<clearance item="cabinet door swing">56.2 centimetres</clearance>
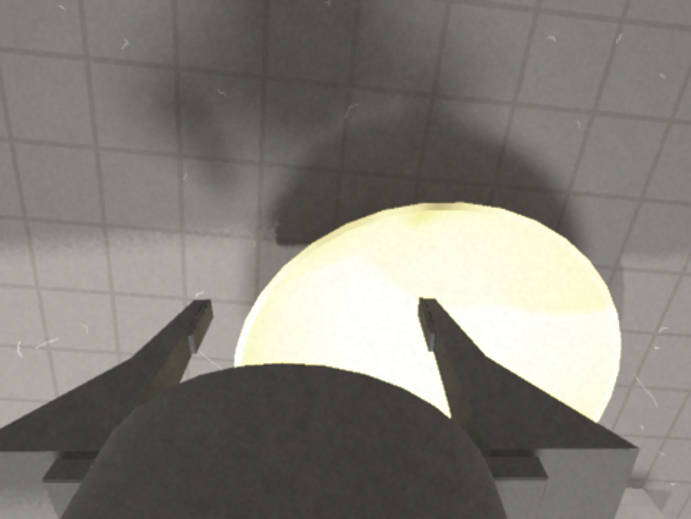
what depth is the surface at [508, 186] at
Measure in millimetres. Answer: It's about 220 millimeters away.
